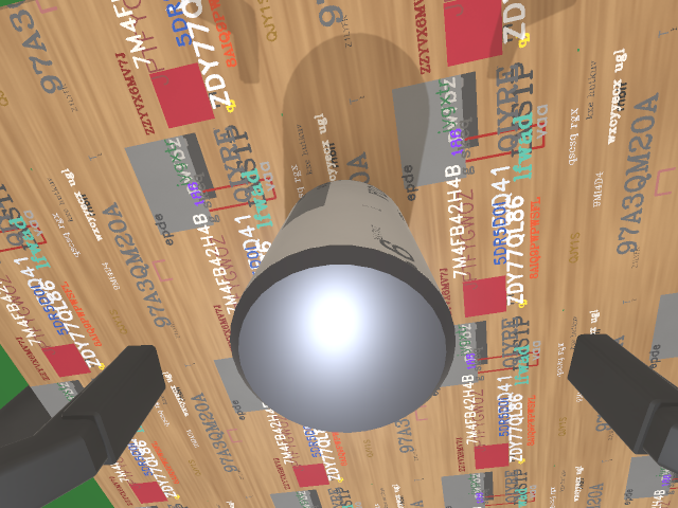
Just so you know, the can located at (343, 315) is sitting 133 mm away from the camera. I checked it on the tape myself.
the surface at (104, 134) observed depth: 246 mm
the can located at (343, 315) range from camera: 133 mm
